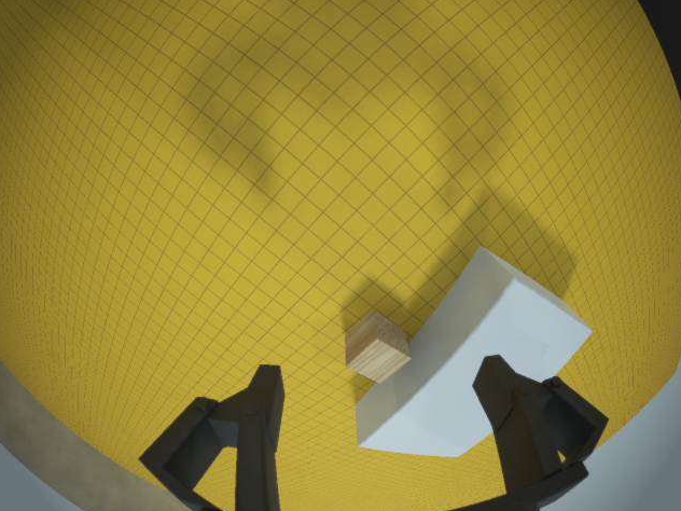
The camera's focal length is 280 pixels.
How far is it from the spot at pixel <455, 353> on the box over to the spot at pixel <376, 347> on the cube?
They're about 38 millimetres apart.
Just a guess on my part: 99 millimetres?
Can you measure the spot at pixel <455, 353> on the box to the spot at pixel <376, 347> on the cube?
38 millimetres or so.
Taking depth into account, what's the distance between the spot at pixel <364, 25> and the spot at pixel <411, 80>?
Close to 33 millimetres.
